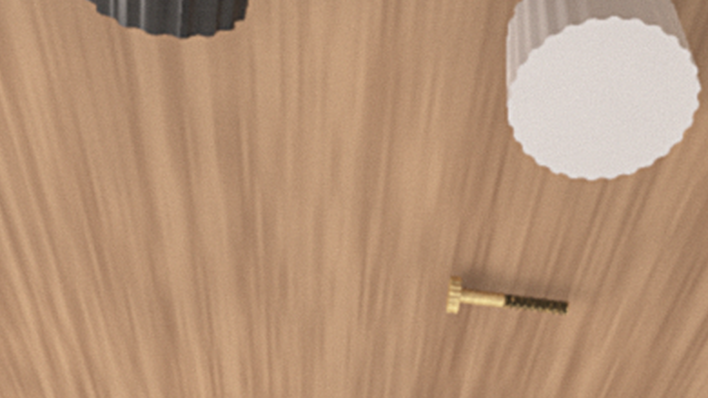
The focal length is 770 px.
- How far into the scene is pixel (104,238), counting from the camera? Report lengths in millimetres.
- approx. 211 mm
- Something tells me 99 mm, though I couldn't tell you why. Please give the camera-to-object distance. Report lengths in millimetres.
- approx. 211 mm
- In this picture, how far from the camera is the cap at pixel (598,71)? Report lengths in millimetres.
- approx. 133 mm
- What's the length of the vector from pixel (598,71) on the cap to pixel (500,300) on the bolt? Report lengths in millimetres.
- approx. 81 mm
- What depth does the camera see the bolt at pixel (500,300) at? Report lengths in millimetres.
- approx. 197 mm
